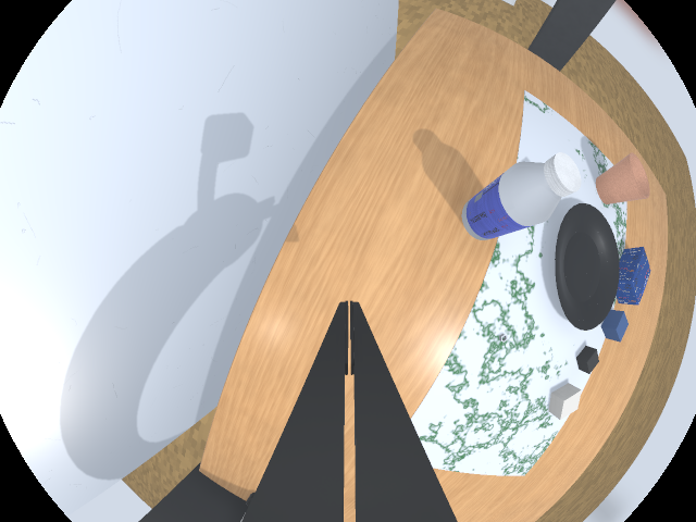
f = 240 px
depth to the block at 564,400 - 20 cm
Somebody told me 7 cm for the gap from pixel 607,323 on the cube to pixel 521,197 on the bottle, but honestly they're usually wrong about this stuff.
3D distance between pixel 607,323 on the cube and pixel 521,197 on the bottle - 35 cm
